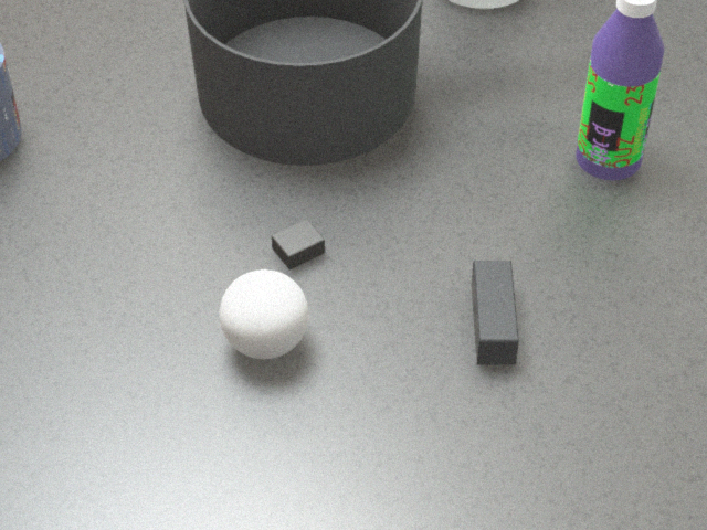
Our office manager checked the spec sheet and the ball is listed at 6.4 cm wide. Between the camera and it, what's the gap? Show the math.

Real size: about 6.4 cm (your figure)
Edges: (220, 314), (307, 314)
Size in pixels = 307 - 220 = 87 px
Focal length: about 1480 px
Depth = focal length * real size / size in pixels = 1480 * 6.4 / 87 = 108.9 cm
